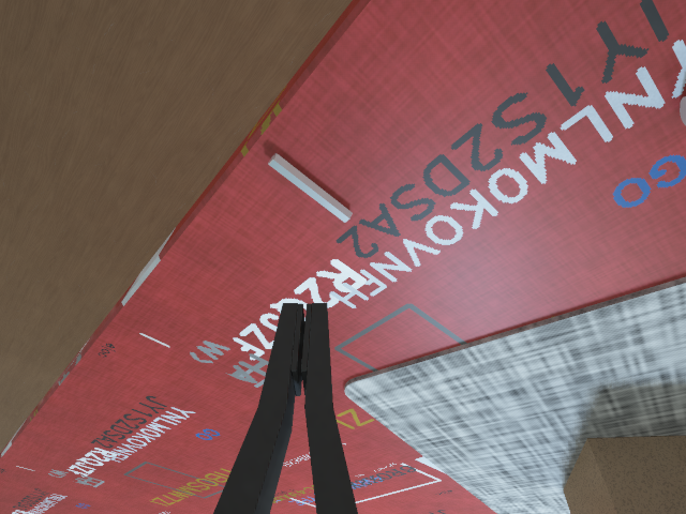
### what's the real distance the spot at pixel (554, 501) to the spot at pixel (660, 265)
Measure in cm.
31.5 centimetres

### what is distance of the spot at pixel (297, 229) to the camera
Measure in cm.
16.4 centimetres

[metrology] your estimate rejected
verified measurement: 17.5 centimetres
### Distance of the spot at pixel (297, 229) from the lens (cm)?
17.5 centimetres

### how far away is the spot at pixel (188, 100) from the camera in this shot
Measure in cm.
98.8 centimetres

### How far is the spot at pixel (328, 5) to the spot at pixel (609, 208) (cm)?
86.6 centimetres

